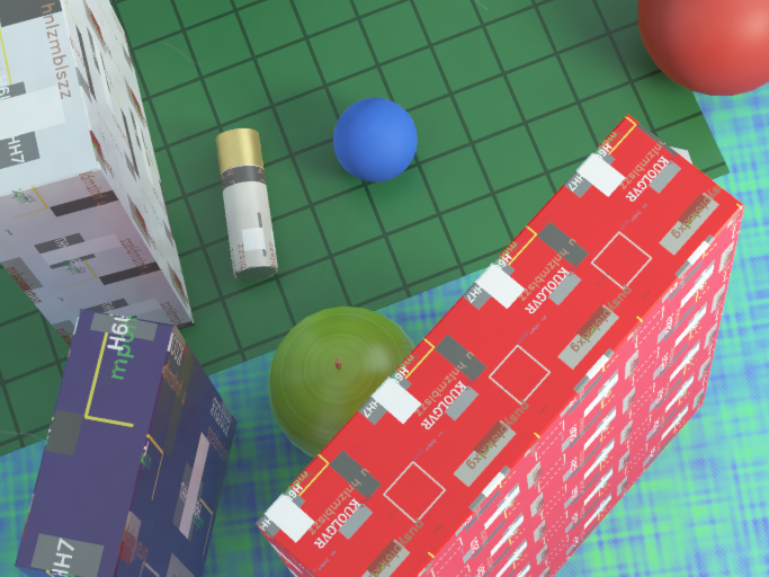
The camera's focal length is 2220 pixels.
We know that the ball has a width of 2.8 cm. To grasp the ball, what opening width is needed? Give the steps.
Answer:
Physical size: about 2.8 cm (given)
So the width is 2.8 cm.
